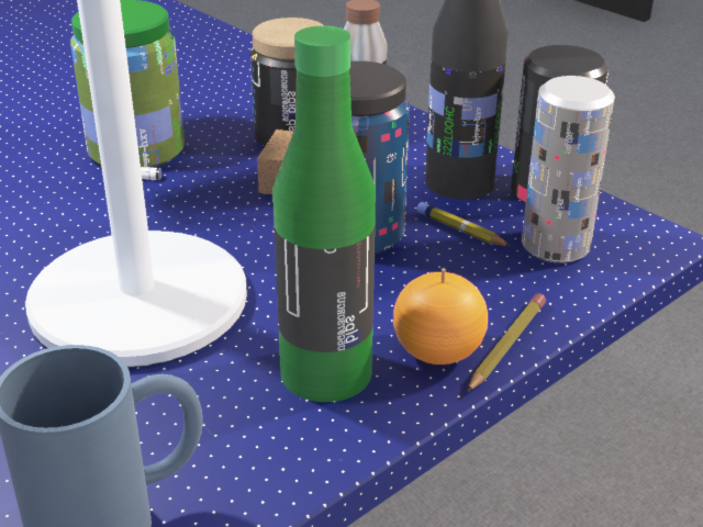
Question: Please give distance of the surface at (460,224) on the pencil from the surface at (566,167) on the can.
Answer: Approximately 11.2 centimetres.

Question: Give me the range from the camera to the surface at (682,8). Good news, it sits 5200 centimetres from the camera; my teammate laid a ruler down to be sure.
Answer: About 326.1 centimetres, going by the photo. Is 5200 centimetres a typo?

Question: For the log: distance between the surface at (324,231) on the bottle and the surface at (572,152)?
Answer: Approximately 23.5 centimetres.

